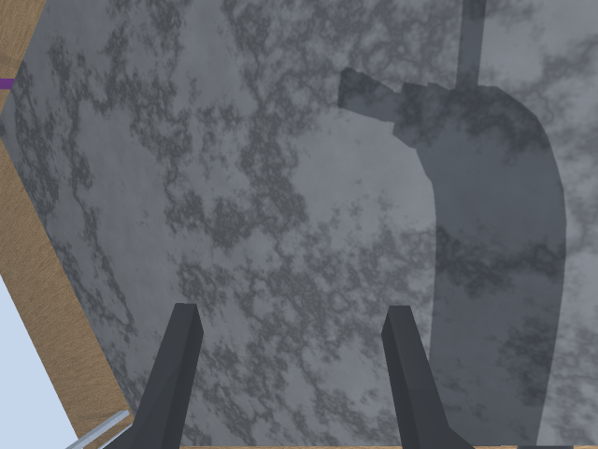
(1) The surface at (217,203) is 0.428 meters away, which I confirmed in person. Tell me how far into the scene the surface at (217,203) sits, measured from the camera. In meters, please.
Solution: 0.428 m
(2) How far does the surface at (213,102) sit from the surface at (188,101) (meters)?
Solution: 0.039 m
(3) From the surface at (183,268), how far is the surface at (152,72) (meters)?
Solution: 0.24 m
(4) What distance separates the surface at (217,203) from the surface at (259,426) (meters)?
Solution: 0.295 m
